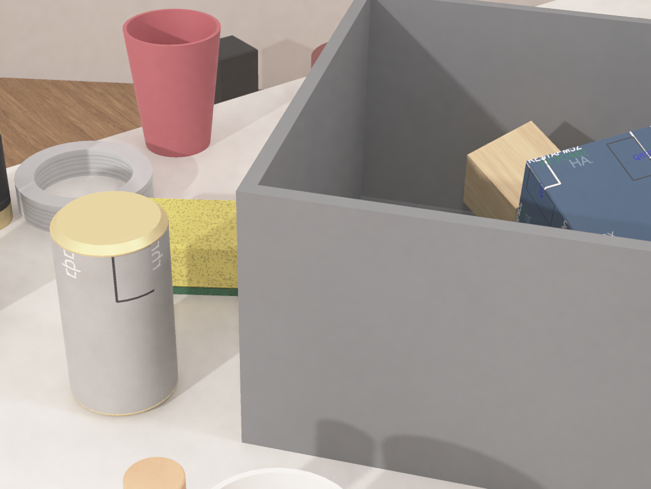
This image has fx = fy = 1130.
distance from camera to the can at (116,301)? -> 627 mm
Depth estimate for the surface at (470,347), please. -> 584 mm
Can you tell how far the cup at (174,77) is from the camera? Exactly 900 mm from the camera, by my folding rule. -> 900 mm
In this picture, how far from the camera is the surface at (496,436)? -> 613 mm
